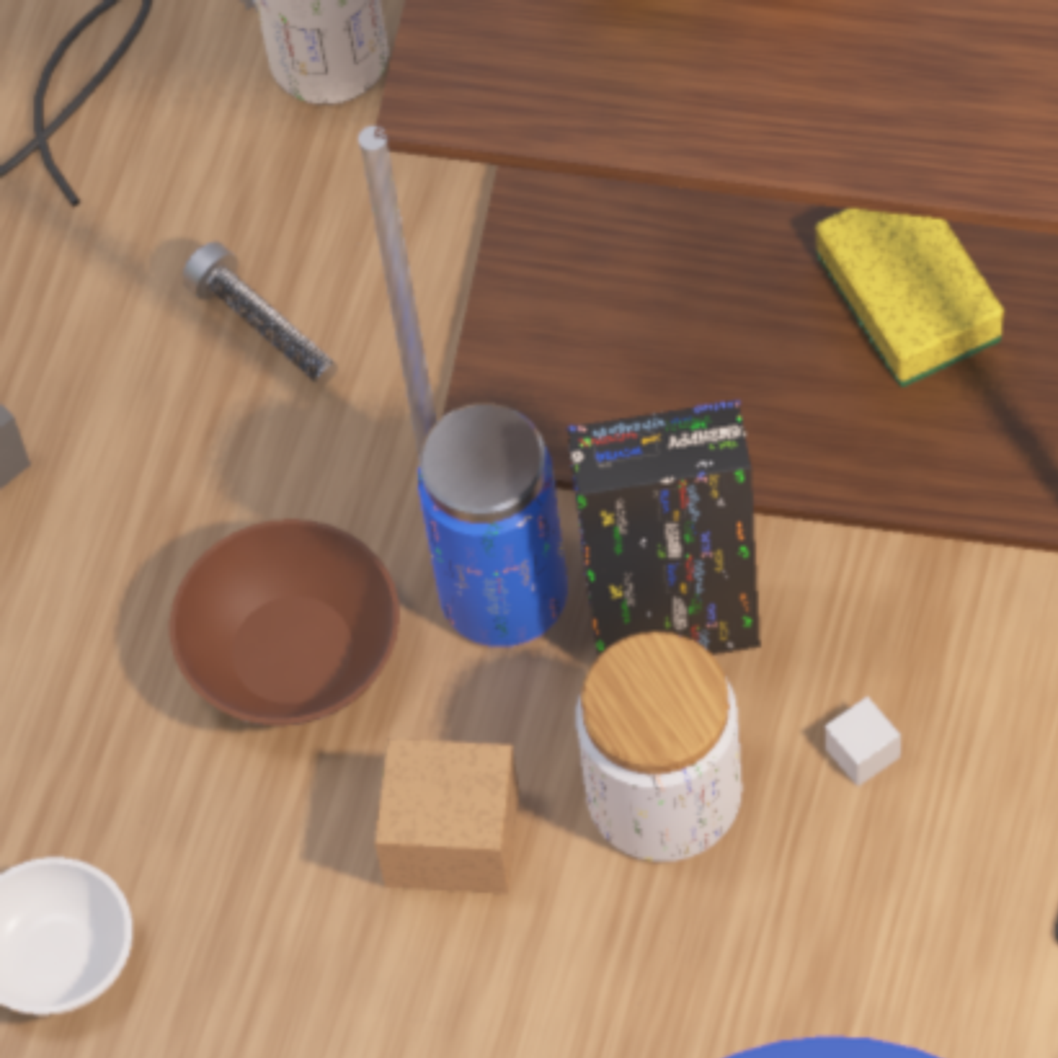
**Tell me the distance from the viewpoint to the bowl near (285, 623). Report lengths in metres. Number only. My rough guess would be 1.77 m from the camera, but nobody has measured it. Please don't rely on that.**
2.33

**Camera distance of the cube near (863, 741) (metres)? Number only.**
2.27

